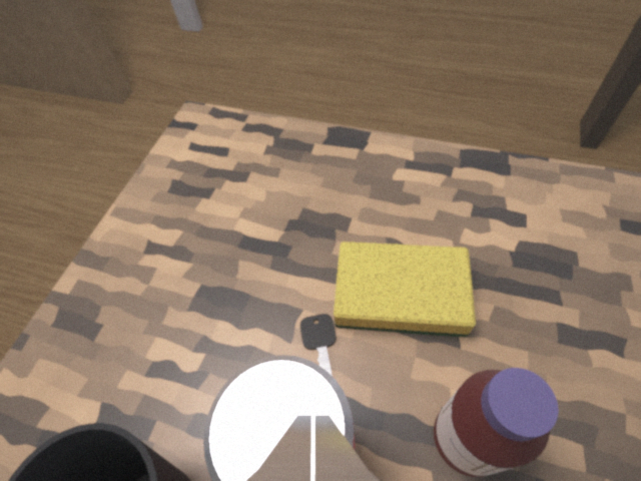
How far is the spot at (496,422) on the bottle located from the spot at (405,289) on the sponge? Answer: approx 13.5 centimetres
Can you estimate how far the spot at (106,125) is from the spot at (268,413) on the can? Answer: The distance is about 200.9 centimetres.
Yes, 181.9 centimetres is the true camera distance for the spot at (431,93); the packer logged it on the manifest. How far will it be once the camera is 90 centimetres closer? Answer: Going by the figure you gave, it's 91.9 centimetres.
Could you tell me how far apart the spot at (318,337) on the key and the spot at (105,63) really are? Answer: I get 191.8 centimetres.
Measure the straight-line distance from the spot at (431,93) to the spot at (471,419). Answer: I get 181.1 centimetres.
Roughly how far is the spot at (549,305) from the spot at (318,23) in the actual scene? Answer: It comes to 220.1 centimetres.
